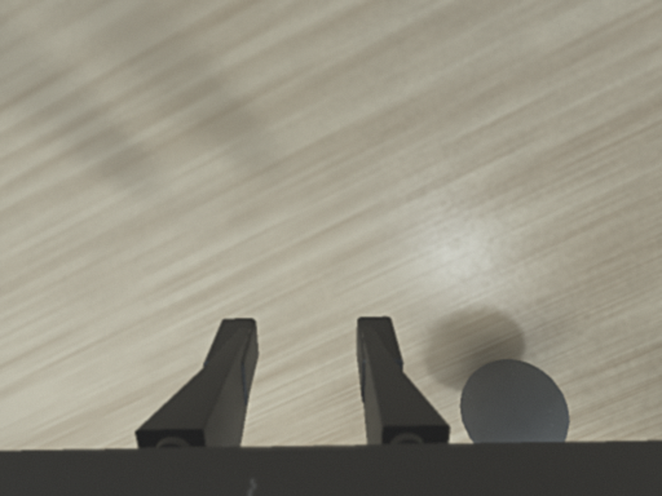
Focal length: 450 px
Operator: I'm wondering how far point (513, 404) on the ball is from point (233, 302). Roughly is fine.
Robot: It comes to 11 centimetres.
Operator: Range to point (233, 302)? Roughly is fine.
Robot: Depth: 16 centimetres.
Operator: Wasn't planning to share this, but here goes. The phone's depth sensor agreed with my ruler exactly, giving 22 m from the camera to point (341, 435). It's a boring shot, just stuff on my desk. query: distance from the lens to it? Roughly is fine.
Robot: Roughly 22 centimetres. The 22 m figure must have the wrong number or unit.
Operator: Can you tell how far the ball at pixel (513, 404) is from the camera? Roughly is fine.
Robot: It's 17 centimetres away.
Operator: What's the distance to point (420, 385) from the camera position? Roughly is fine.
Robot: Estimated at 21 centimetres.
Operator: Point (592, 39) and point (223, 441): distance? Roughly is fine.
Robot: They're about 15 centimetres apart.
